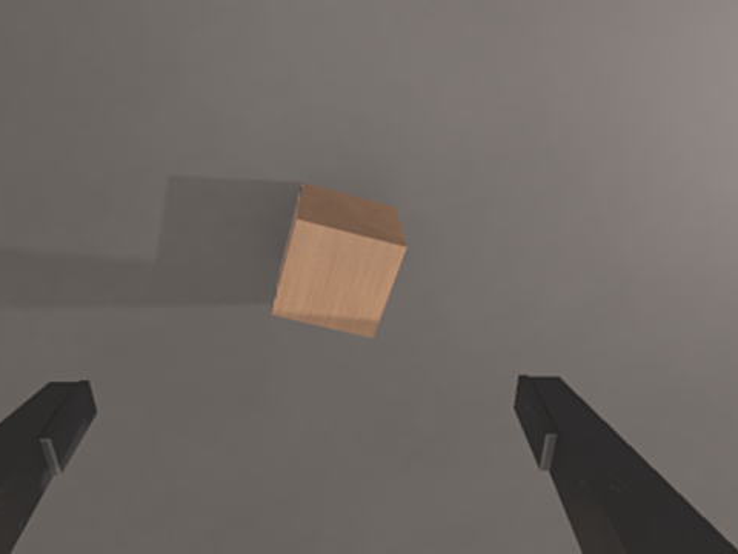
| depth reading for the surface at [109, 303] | 17.3 cm. |
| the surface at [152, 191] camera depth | 15.7 cm. |
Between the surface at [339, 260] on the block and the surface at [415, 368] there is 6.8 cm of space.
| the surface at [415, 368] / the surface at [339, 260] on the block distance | 6.8 cm. |
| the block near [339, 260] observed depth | 14.3 cm. |
